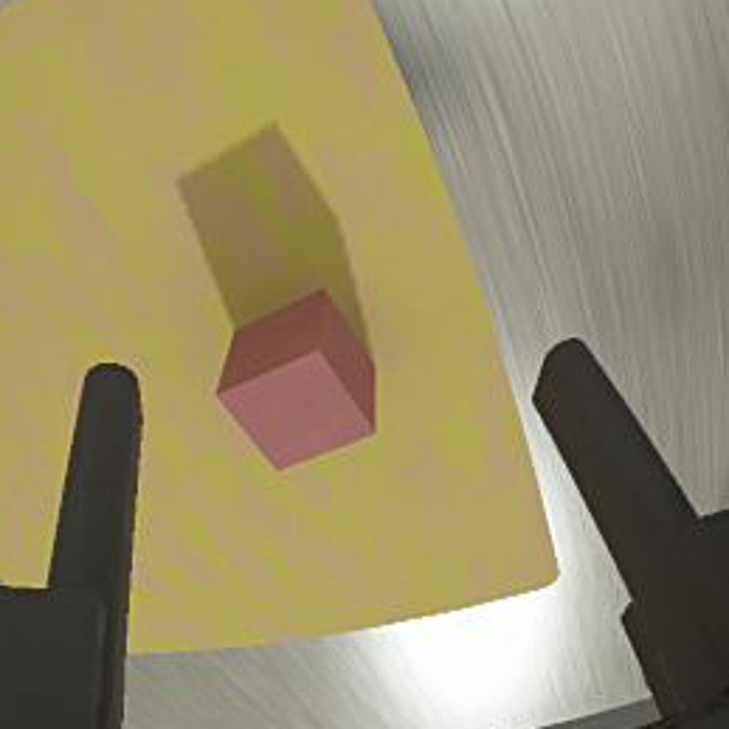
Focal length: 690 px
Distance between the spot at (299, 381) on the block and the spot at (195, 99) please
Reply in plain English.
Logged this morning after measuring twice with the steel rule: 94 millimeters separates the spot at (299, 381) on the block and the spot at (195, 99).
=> It comes to 94 millimeters.
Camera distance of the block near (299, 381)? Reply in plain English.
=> The depth is 213 millimeters.
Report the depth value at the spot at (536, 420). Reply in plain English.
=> The camera is 275 millimeters from the spot at (536, 420).
